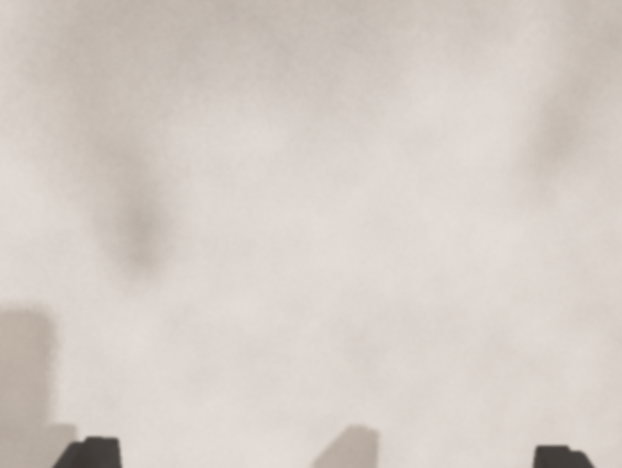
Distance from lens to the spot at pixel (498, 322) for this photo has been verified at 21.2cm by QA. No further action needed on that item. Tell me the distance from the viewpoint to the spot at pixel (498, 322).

21.2cm

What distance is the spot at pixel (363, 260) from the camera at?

19.5cm

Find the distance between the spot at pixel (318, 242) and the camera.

19cm

